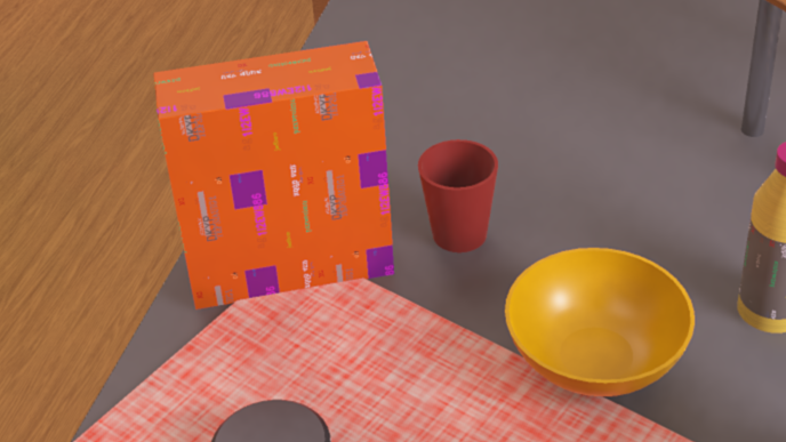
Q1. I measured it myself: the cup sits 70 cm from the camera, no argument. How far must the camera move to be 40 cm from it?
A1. Going by the figure you gave, it's 30 cm.

